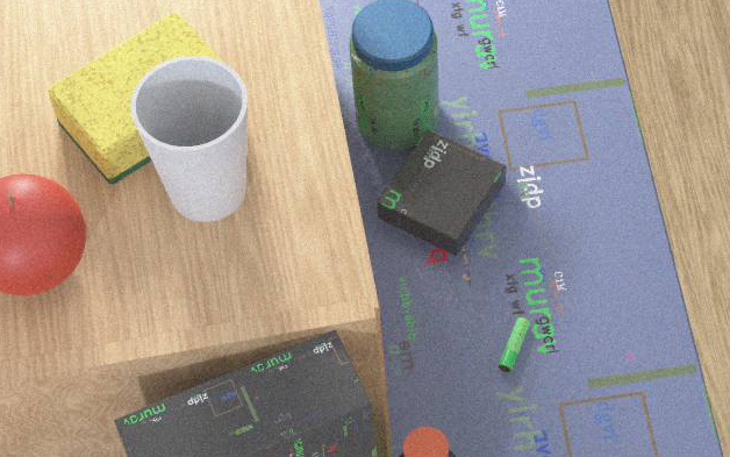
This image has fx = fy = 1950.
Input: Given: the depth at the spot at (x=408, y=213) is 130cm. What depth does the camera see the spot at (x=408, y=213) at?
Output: 130cm from the camera.
